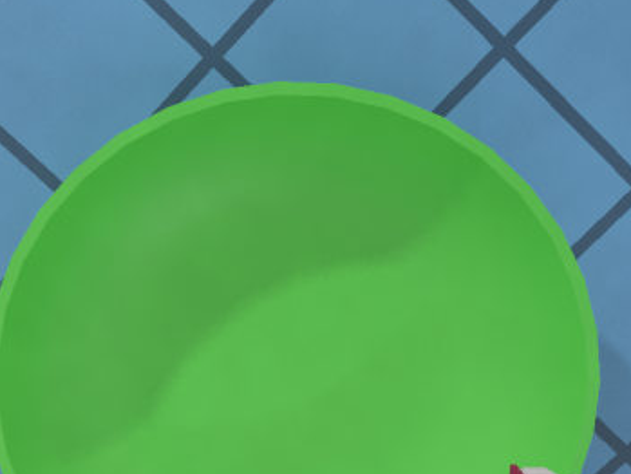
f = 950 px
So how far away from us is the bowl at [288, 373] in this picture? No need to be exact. ~26 cm
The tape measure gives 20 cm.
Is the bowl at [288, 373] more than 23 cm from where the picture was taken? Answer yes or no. no
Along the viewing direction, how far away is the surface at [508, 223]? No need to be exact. ~18 cm
